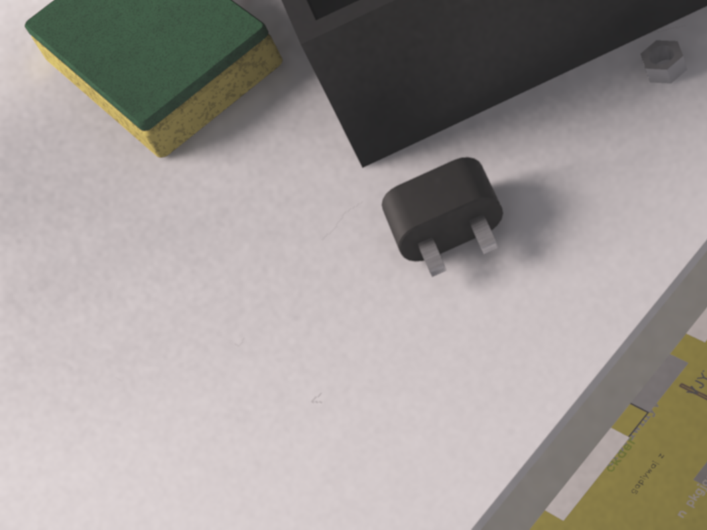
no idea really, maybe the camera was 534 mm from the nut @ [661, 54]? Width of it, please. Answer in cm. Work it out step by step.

Distance ≈ 75.9 cm
Opposite edges: (644, 68), (682, 55)
Span in the image = √((682 − 644)² + (68 − 55)²) = 40 px
Focal length ≈ 1870 px
True span = distance × span in the image / focal length = 75.9 × 40 / 1870 = 1.6 cm
